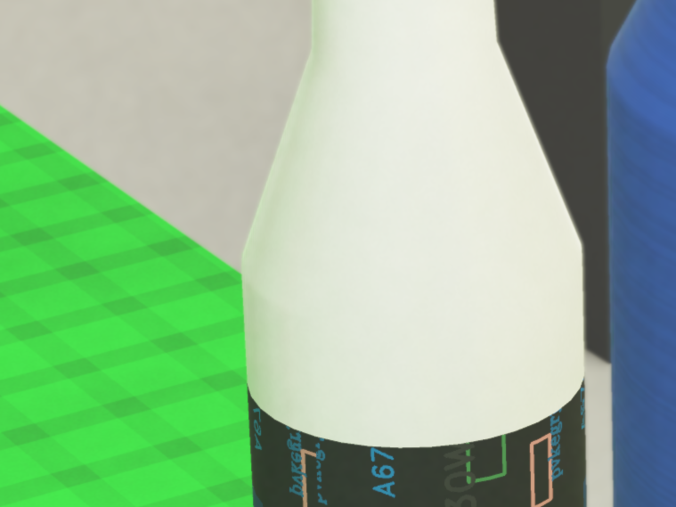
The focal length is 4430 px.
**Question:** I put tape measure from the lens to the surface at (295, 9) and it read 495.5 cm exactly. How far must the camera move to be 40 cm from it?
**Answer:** 455.5 cm

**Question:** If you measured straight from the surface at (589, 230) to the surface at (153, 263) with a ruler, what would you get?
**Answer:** About 259.5 cm

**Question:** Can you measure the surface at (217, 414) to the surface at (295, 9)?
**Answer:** About 363 cm

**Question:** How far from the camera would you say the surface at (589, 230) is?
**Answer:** About 402.5 cm

